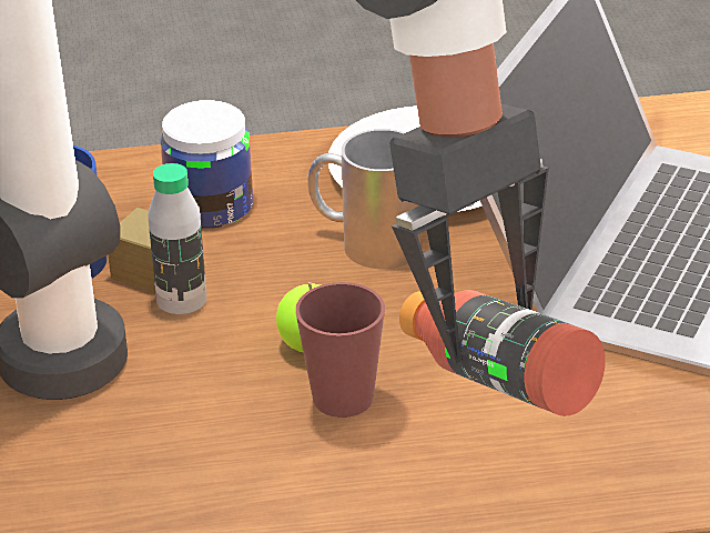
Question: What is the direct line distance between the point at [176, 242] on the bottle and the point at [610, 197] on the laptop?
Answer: 429 mm

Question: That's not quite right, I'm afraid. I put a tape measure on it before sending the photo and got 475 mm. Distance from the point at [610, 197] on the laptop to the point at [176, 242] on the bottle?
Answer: 475 mm

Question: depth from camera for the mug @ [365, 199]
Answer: 1878 mm

